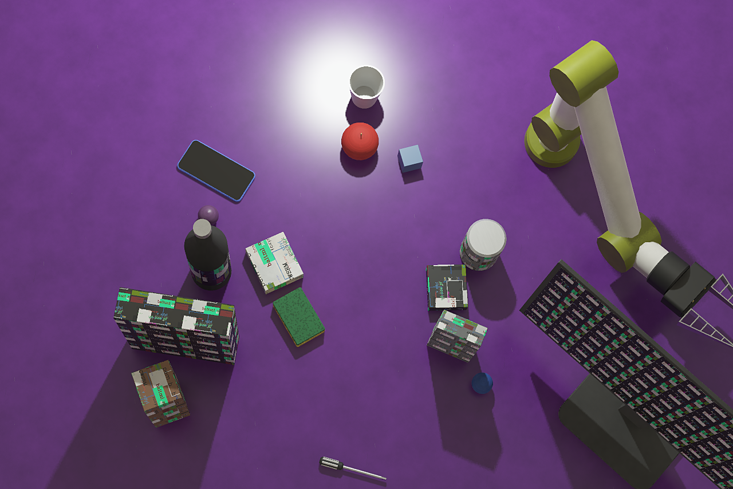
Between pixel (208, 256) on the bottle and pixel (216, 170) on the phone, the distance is 0.3 metres.
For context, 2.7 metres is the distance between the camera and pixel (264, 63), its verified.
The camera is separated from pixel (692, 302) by 2.5 metres.
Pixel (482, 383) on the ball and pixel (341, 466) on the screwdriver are 0.3 metres apart.
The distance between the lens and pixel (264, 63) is 2.7 metres.
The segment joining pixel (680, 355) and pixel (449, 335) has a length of 0.5 metres.
